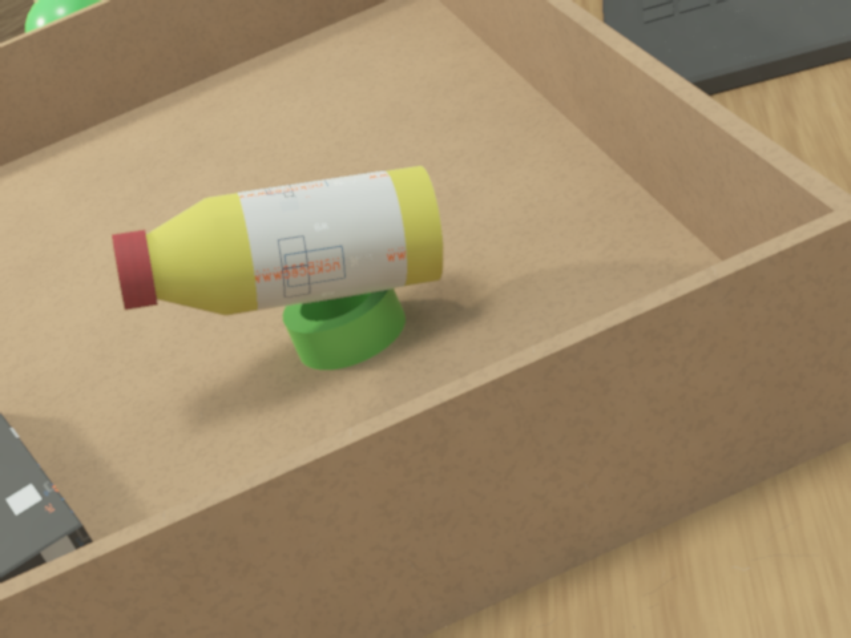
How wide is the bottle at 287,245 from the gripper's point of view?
4.5 cm
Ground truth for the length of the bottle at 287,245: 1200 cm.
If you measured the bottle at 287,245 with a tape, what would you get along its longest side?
I think there's been a mix-up: it looks like 12.4 cm, not 1200 cm.
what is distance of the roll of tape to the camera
56.5 cm
